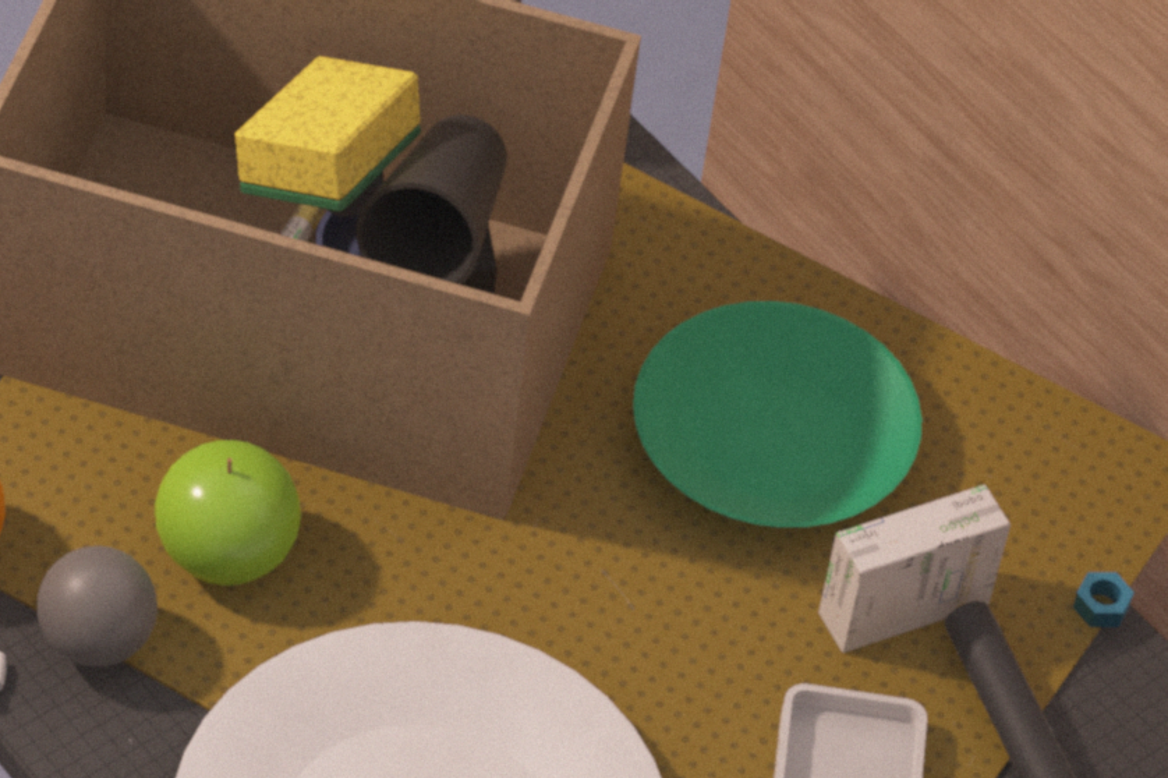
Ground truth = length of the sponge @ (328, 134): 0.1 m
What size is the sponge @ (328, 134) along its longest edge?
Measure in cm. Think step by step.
Actual span ≈ 10.0 cm (given)
So the length is 10.0 cm.
